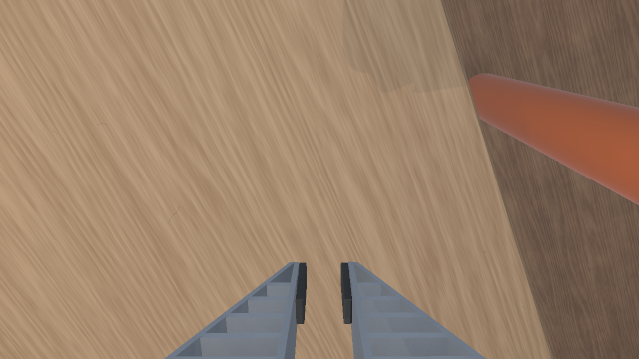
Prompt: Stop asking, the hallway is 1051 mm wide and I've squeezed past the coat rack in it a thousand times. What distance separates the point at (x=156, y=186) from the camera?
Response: It's about 292 mm away.

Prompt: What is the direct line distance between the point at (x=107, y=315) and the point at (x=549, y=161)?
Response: Close to 916 mm.

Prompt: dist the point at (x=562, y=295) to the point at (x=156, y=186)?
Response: I get 1075 mm.

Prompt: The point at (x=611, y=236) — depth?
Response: 974 mm or so.

